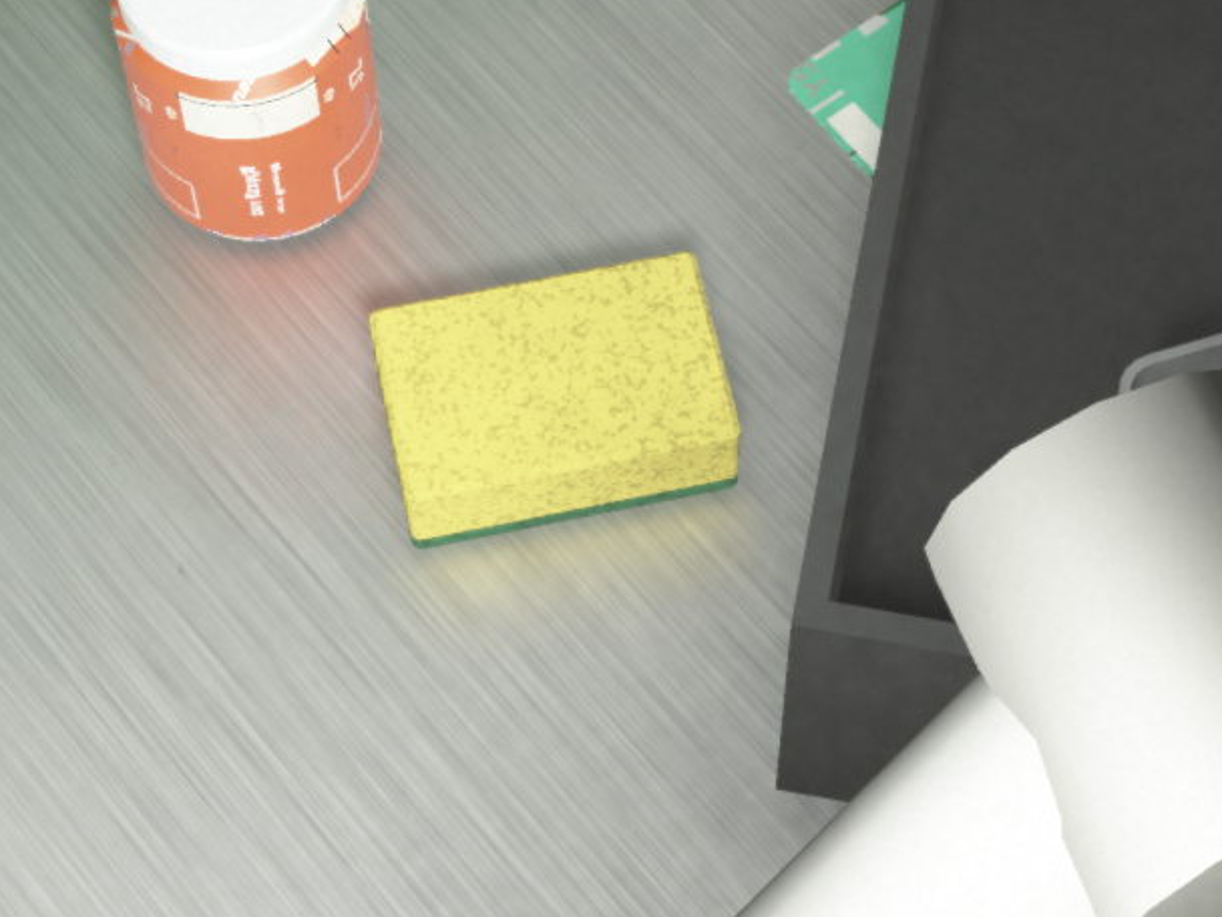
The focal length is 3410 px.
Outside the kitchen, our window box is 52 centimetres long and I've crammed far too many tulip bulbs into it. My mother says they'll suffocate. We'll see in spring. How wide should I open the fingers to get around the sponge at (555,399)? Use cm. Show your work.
Depth: about 104.8 cm
Edge pixels: (534, 280), (581, 515)
Span in the image = sqrt((581 - 534)^2 + (515 - 280)^2) = 240 px
Physical span = depth * span in the image / focal length = 104.8 * 240 / 3410 = 7.4 cm
